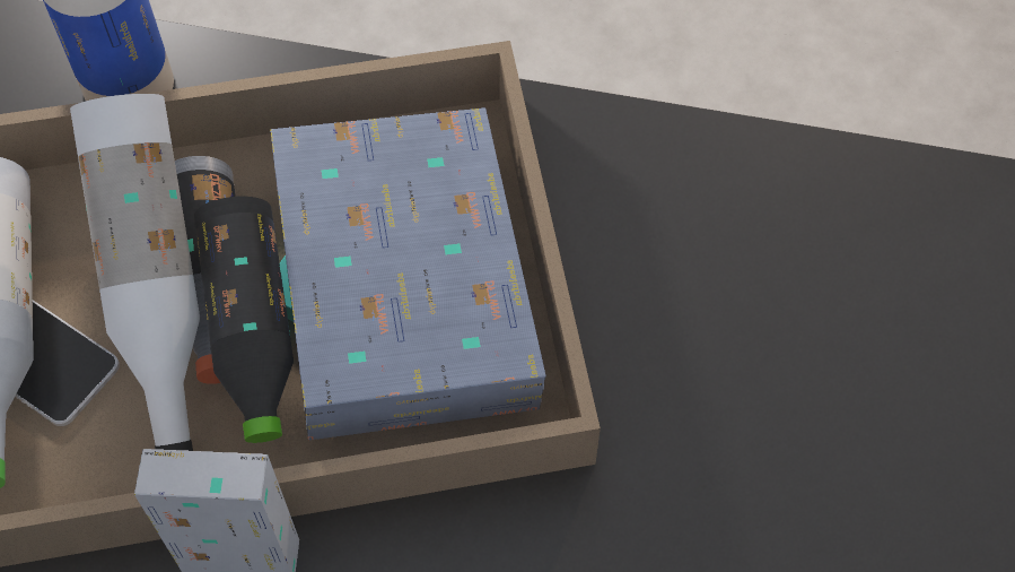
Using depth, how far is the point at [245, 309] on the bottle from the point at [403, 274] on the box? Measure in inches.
5.4
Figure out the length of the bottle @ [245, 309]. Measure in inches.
8.1
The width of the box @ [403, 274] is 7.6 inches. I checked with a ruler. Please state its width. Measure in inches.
7.6
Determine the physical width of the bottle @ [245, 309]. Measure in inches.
2.5
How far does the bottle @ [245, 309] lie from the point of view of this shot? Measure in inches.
46.1
